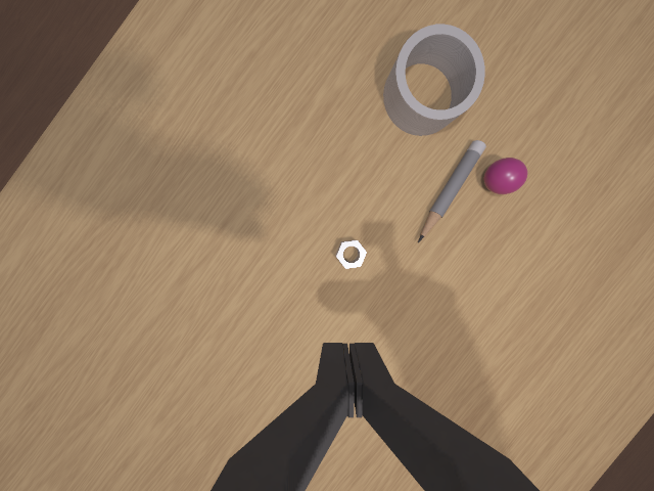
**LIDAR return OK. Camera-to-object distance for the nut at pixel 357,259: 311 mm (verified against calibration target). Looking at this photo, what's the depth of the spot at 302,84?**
~303 mm

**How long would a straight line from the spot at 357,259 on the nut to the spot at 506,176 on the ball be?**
~192 mm

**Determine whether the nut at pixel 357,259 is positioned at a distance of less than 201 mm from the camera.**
no

